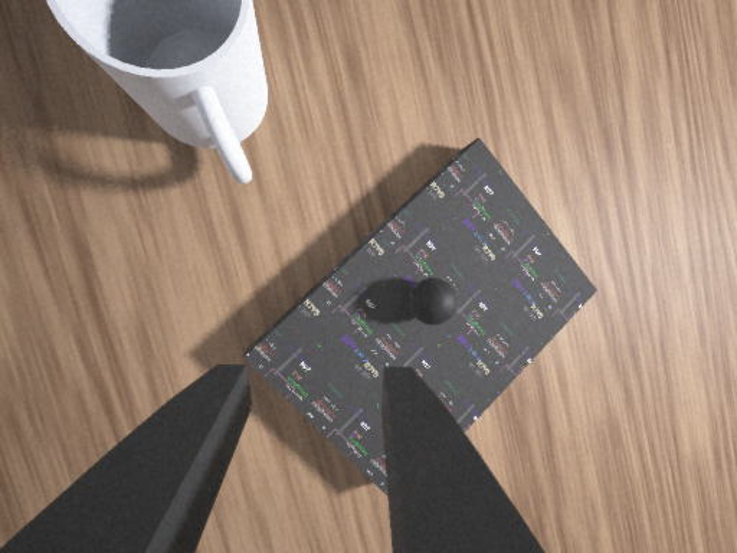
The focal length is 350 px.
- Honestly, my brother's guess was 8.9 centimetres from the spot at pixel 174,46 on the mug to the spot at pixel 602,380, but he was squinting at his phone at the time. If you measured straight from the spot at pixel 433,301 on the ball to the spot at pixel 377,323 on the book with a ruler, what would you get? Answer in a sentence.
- They're about 4.3 centimetres apart.
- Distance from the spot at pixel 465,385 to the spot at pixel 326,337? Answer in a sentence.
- I'd say 10.2 centimetres.
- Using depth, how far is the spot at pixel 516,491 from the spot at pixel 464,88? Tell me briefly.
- Just about 31.5 centimetres.
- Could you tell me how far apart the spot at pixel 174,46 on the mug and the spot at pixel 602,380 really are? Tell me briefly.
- roughly 39.7 centimetres
